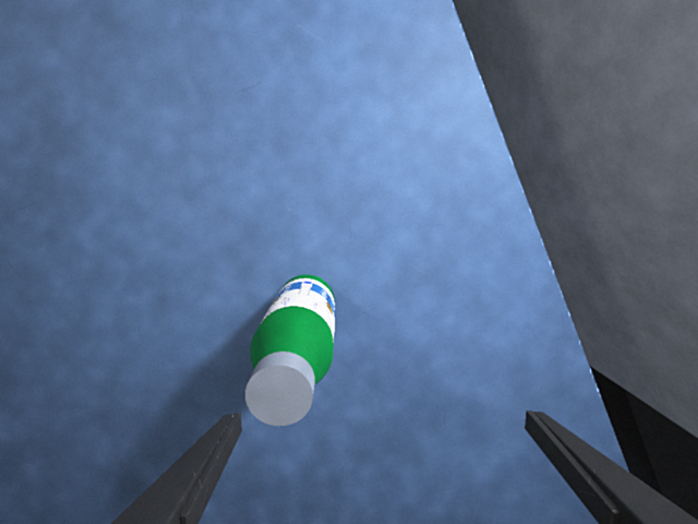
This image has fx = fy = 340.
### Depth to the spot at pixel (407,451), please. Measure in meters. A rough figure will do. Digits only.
0.32

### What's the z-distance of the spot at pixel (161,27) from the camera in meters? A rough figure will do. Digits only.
0.24

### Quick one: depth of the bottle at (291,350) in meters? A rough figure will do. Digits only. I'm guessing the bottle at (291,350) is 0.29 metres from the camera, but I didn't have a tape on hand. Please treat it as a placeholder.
0.16

